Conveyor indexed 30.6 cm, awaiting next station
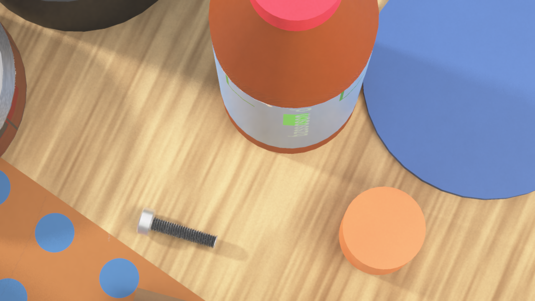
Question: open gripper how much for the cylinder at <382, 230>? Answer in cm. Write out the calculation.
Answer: Depth ≈ 54.5 cm
Edge pixels: (345, 212), (419, 249)
Apparent size = sqrt((419 - 345)^2 + (249 - 212)^2) = 83 px
Focal length ≈ 1410 px
Real size = depth * apparent size / focal length = 54.5 * 83 / 1410 = 3.2 cm
